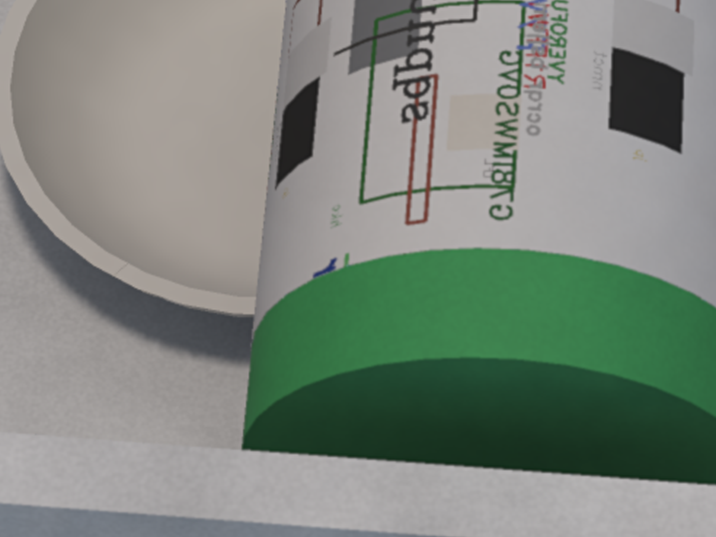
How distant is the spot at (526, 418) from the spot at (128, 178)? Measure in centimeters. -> 11.5 centimeters
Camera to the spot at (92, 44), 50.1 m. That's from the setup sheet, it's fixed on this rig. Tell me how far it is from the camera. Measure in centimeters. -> About 50.1 centimeters, going by the photo. Is 50.1 m a typo?
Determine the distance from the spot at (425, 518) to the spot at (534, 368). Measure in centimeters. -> 2.3 centimeters
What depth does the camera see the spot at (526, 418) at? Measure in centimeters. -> 39.7 centimeters
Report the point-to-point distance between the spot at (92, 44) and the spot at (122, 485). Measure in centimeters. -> 13.4 centimeters
